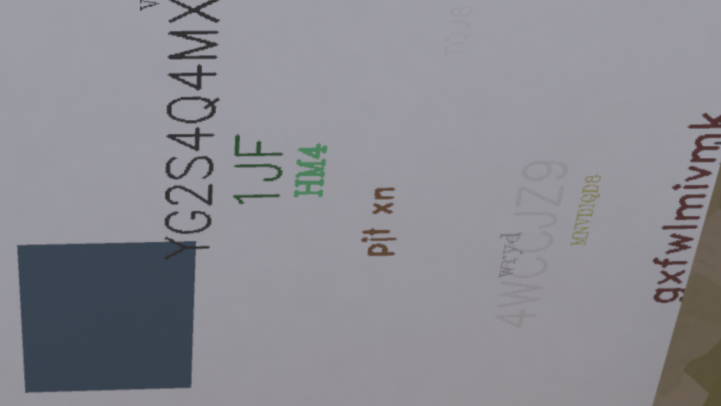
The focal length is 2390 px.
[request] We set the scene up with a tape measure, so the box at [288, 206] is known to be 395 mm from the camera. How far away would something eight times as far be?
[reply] 3160 mm
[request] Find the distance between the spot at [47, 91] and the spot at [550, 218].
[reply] 89 mm
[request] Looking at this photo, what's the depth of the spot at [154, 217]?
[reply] 394 mm
